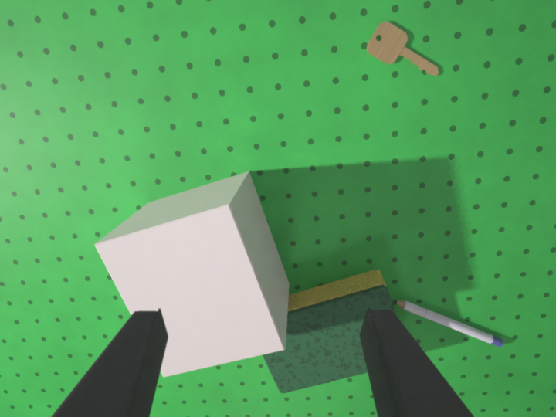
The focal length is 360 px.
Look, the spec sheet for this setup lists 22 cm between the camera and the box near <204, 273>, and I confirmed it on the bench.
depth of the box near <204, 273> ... 22 cm
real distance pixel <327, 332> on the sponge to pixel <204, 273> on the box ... 13 cm
